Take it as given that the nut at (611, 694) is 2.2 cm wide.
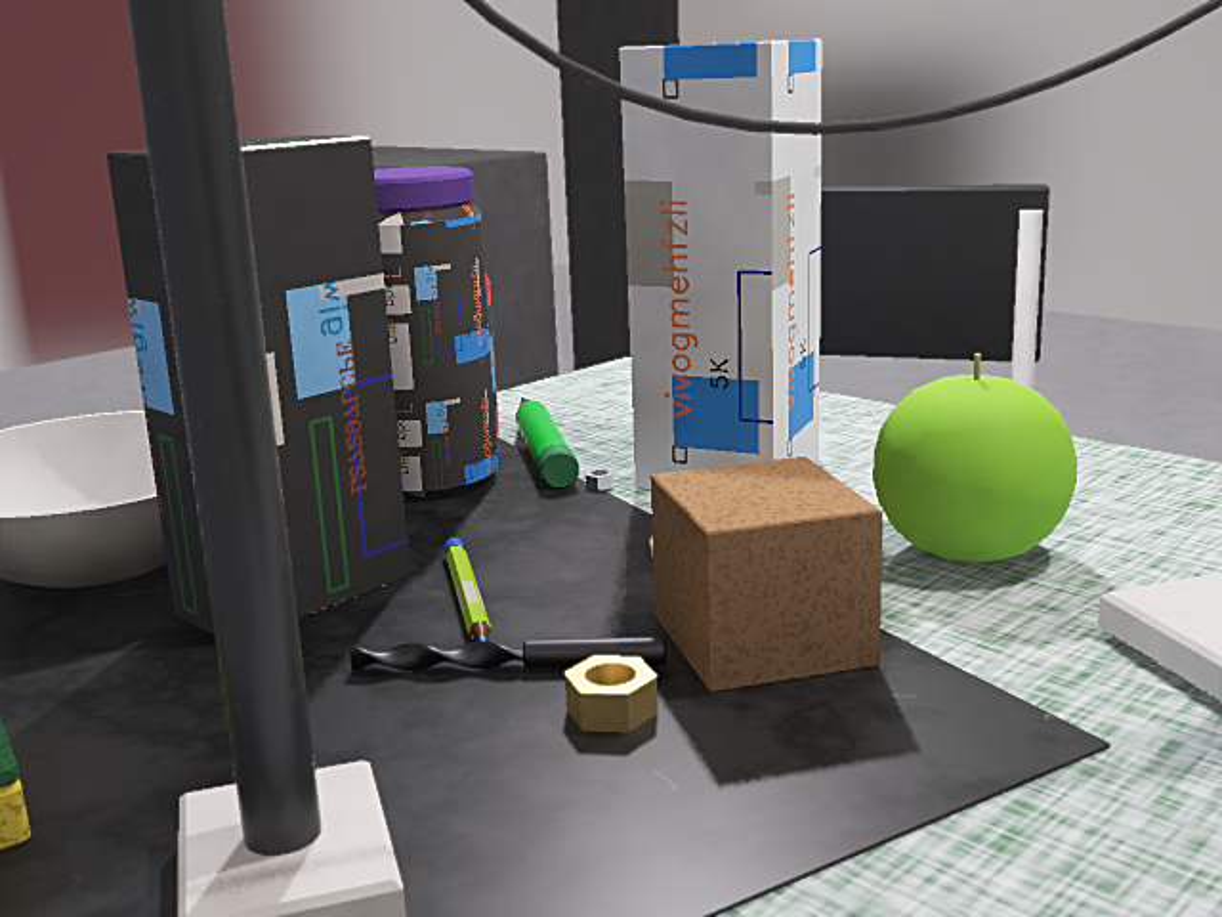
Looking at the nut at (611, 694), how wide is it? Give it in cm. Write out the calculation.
Real size = 2.2 cm (from the question)
Answer: 2.2 cm
